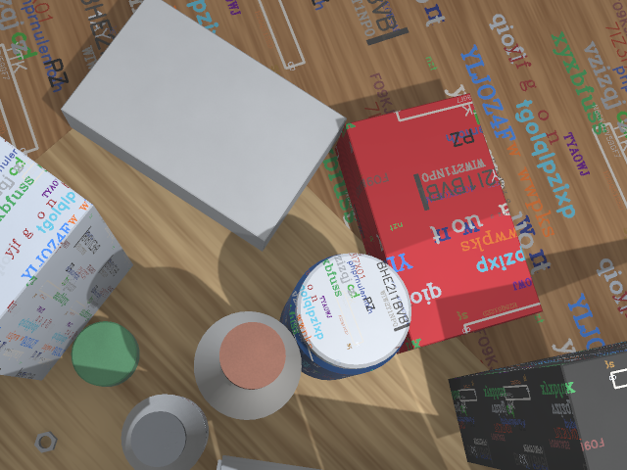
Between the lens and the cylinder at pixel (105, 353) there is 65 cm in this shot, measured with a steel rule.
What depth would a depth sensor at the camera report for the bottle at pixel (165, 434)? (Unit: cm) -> roughly 52.7 cm
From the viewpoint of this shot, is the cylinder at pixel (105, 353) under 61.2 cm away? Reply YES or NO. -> NO
